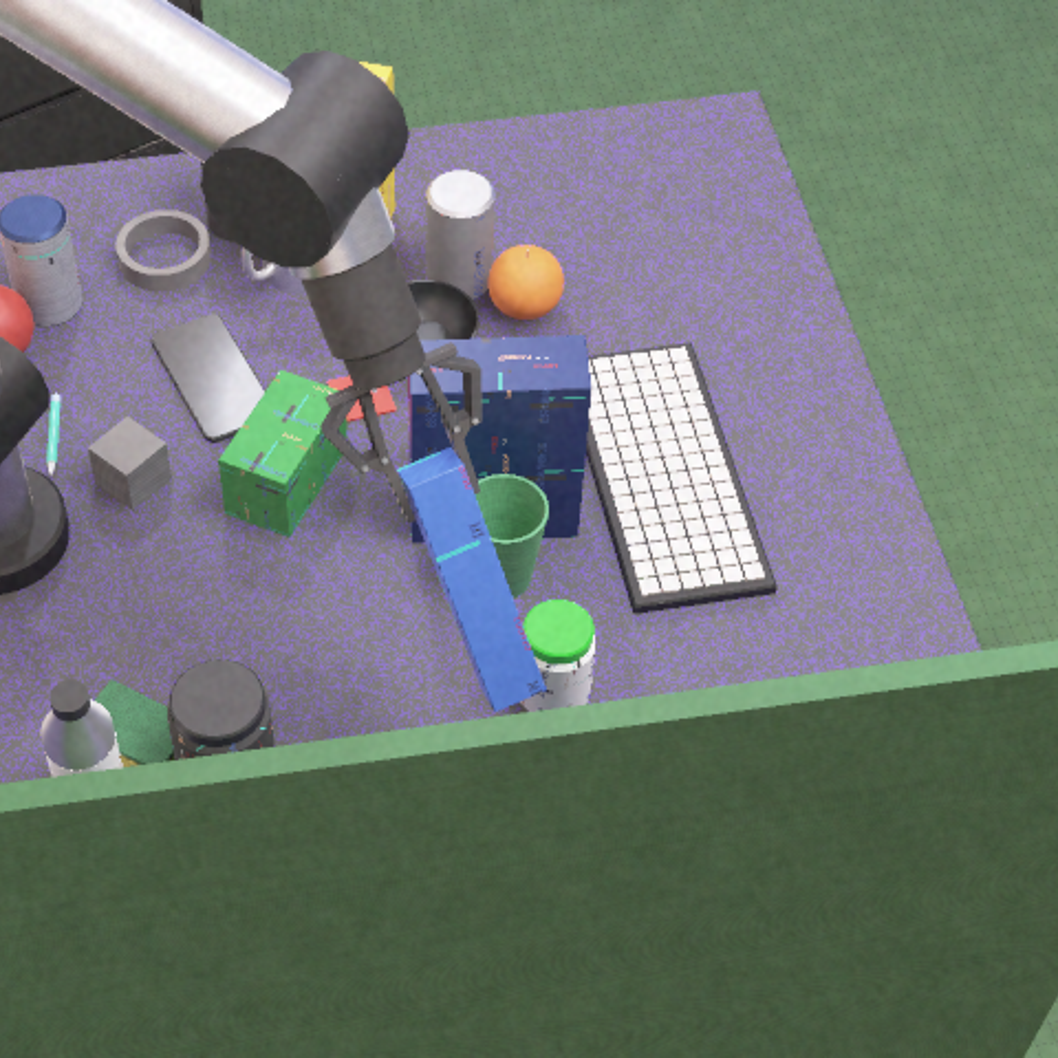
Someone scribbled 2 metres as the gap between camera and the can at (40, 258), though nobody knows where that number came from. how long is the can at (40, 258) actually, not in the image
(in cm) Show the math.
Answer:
Depth ≈ 198.4 cm
Endpoints: (27, 197), (53, 325)
Apparent size = √((53 - 27)² + (325 - 197)²) = 131 px
Focal length ≈ 2040 px
Physical size = depth × apparent size / focal length = 198.4 × 131 / 2040 = 12.7 cm
